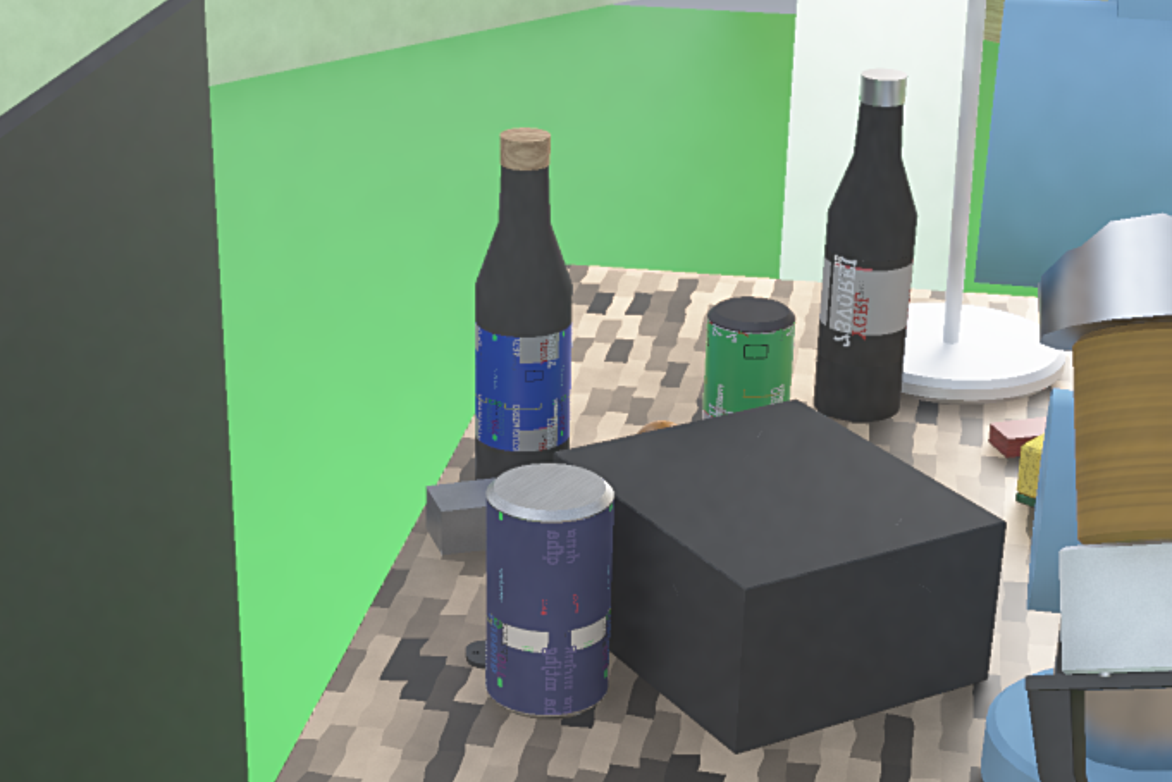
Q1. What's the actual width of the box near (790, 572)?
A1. approximately 20.4 cm

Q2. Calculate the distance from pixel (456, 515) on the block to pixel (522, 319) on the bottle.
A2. approximately 12.5 cm

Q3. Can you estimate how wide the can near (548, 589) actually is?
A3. approximately 6.4 cm

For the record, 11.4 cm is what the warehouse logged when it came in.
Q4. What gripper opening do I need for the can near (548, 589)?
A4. 11.4 cm

